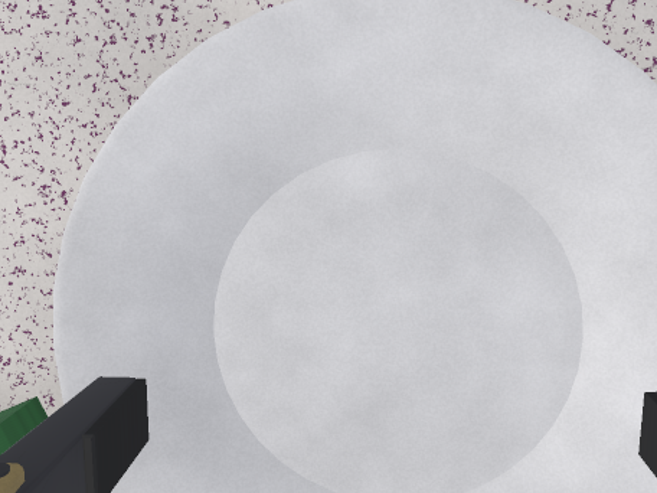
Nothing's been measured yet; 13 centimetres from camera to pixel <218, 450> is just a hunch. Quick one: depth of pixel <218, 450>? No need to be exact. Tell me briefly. Its depth is about 20 centimetres.
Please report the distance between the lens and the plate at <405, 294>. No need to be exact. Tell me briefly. About 19 centimetres.
